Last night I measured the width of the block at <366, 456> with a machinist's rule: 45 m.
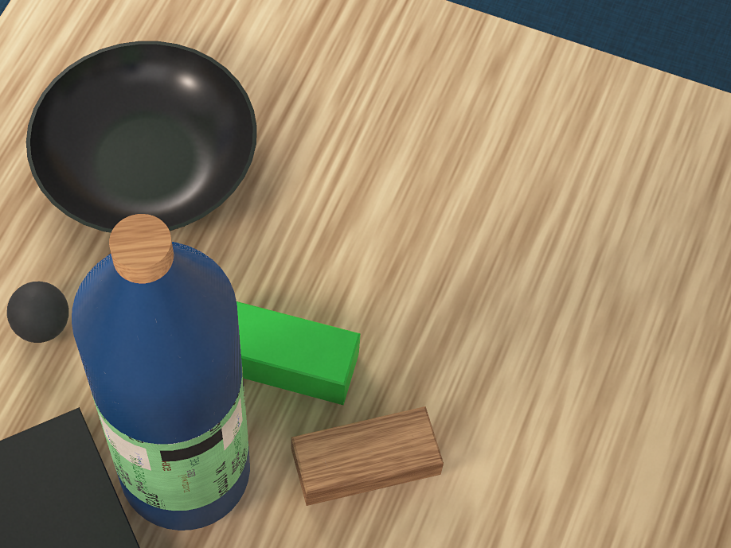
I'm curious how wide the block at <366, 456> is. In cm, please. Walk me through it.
45 m can't be right, so I'll go by the picture.
Depth ≈ 95.9 cm
Edge pixels: (359, 422), (375, 489)
Apparent span = sqrt((375 - 359)^2 + (489 - 422)^2) = 69 px
Focal length ≈ 1470 px
True span = depth * apparent span / focal length = 95.9 * 69 / 1470 = 4.5 cm
